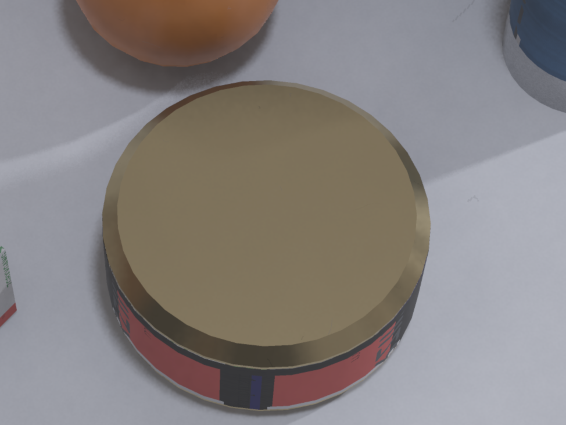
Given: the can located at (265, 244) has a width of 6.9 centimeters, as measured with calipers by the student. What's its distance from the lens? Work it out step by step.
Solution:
Real span = 6.9 cm (your figure)
Edges: (103, 245), (429, 245)
Span in pixels = 429 − 103 = 326 px
Focal length ≈ 1850 px
Distance = focal length × real span / span in pixels = 1850 × 6.9 / 326 = 39.2 cm
